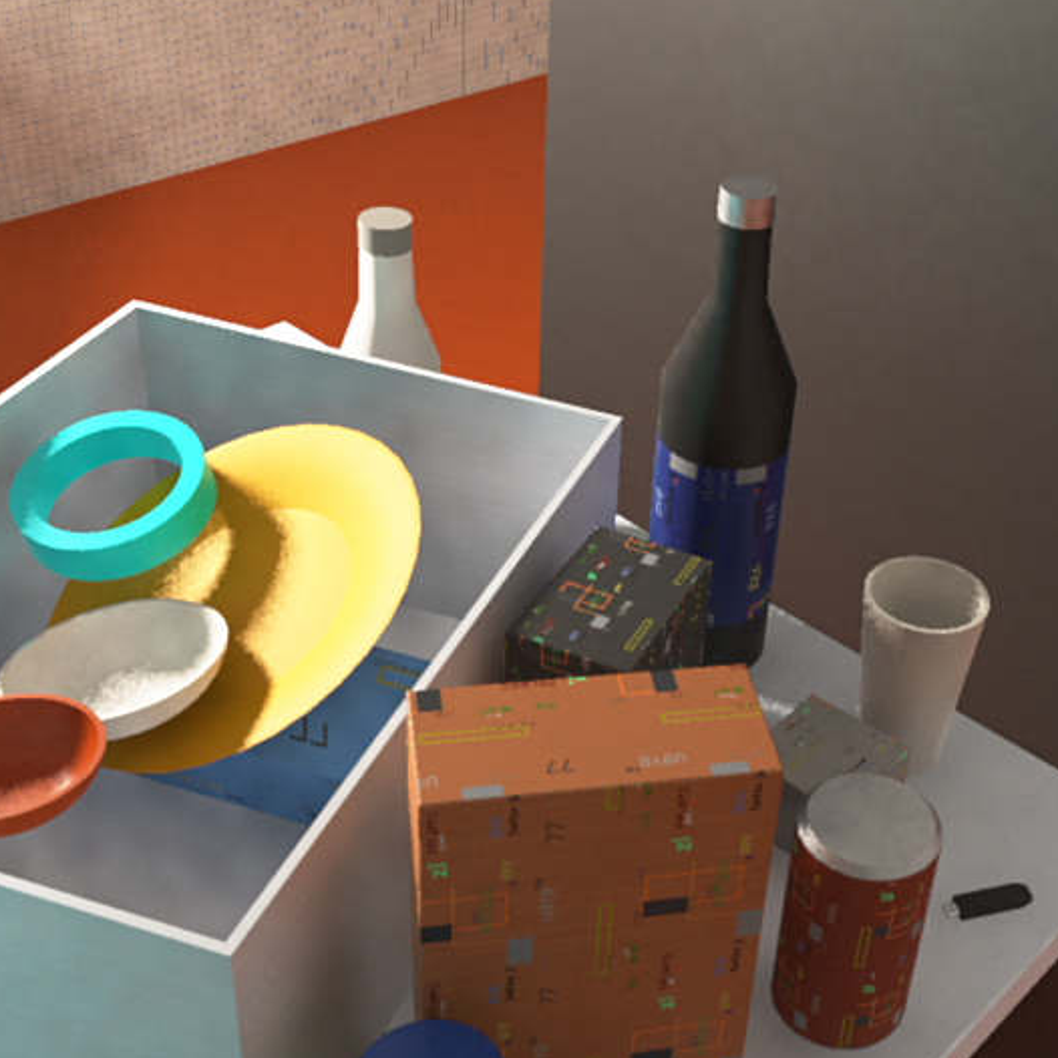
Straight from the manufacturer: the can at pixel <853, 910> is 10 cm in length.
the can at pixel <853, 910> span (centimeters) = 10
